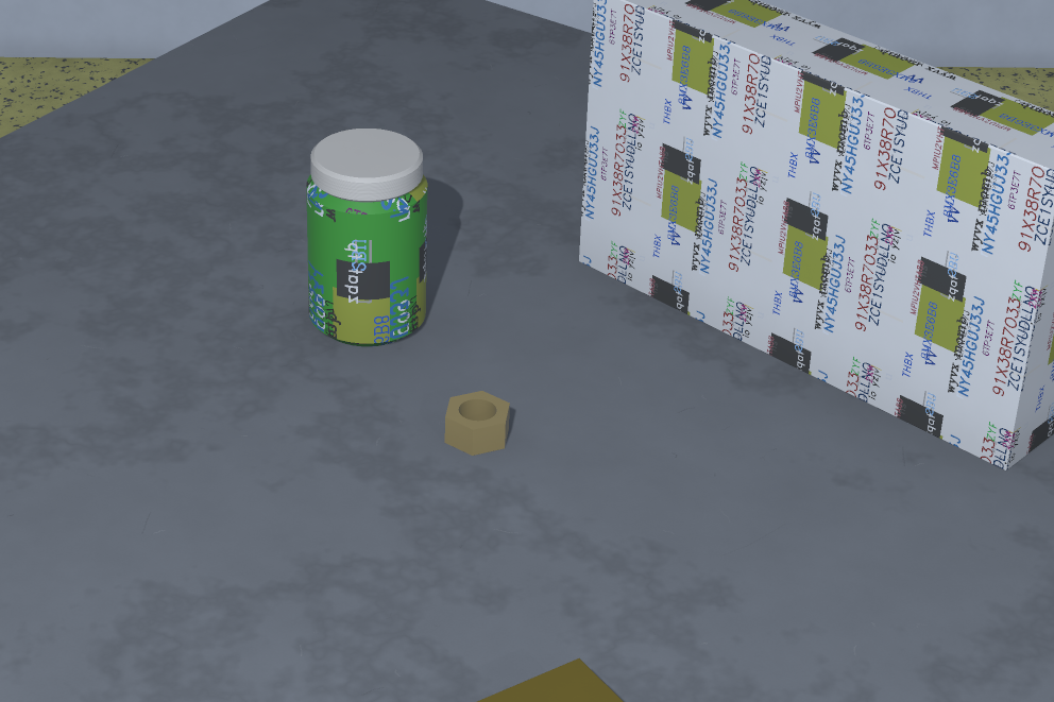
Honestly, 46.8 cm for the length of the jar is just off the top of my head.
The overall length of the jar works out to 12.1 cm.
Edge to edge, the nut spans 3.3 cm.
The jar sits 121.7 cm from the camera.
